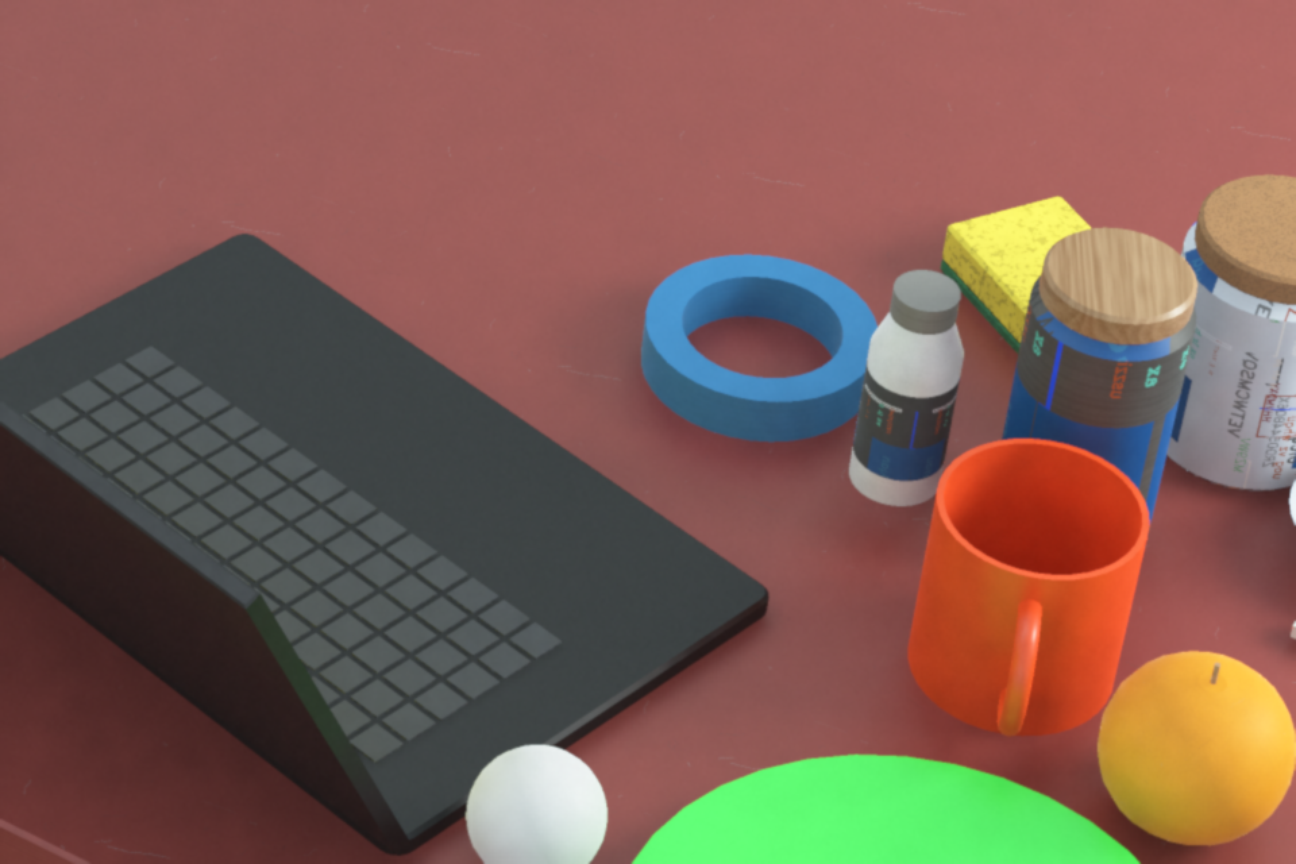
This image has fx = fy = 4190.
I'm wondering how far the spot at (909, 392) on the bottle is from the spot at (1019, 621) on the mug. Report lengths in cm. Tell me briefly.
They're about 16 centimeters apart.
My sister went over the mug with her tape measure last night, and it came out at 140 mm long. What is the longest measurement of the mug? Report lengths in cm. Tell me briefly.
14 centimeters.
